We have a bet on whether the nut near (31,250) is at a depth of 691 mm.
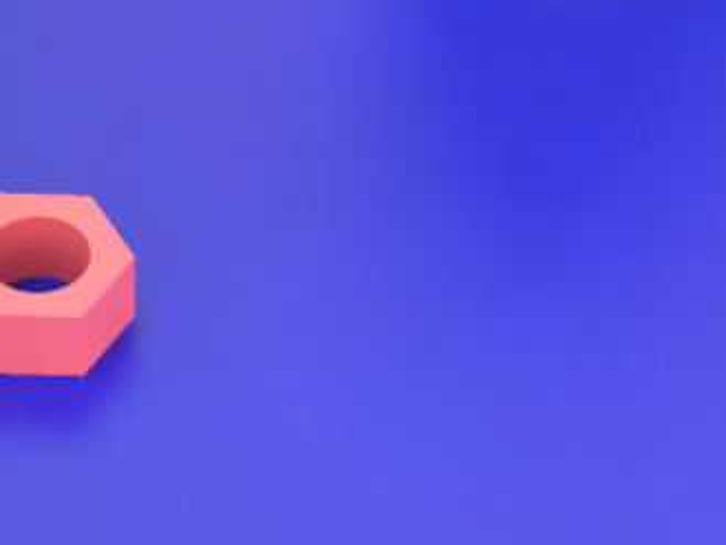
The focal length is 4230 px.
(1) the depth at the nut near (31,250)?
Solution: I'd say 494 mm.
